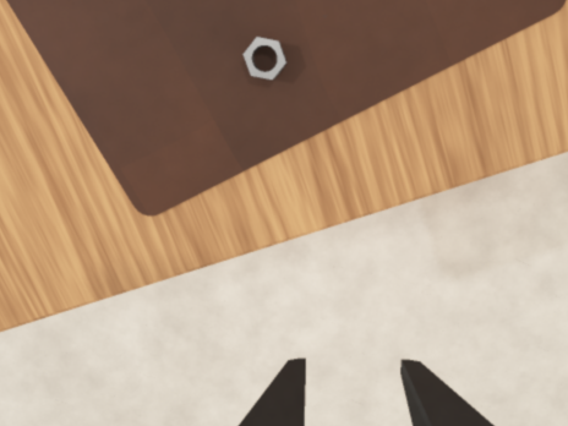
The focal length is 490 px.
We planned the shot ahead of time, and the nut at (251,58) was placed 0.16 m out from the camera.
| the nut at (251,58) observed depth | 0.16 m |
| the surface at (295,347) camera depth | 0.776 m |
